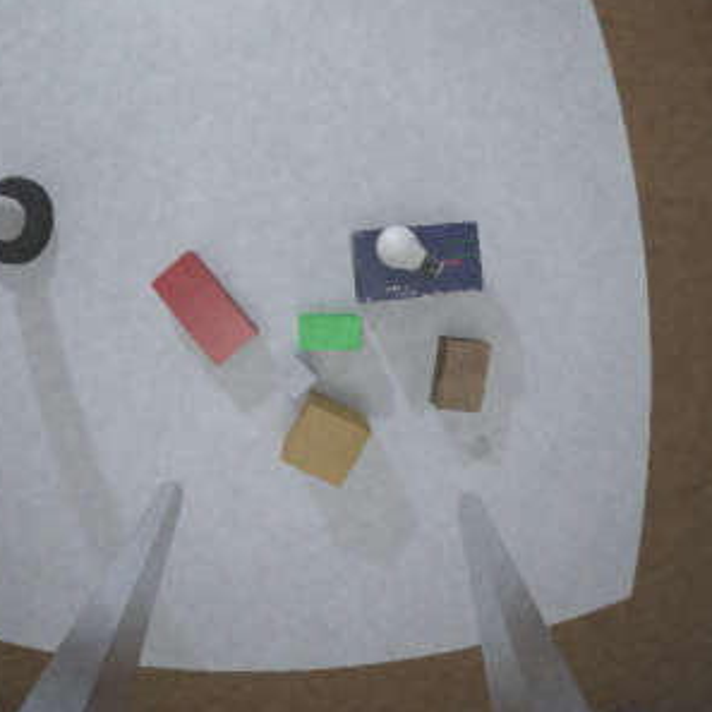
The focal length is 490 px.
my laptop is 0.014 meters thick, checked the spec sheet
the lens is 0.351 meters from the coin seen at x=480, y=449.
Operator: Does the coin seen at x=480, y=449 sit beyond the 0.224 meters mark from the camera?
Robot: yes
